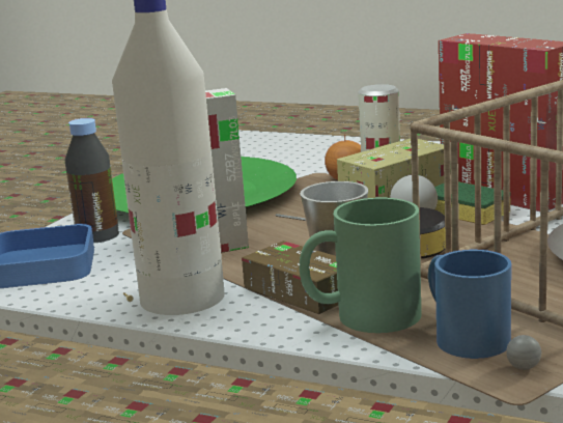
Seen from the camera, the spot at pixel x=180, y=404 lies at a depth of 2741 millimetres.
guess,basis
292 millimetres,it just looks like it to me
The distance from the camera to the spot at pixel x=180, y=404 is 2741 millimetres.
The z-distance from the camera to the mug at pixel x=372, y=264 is 917 millimetres.
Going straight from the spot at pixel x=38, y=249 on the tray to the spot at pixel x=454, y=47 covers 565 millimetres.
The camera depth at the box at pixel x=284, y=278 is 1009 millimetres.
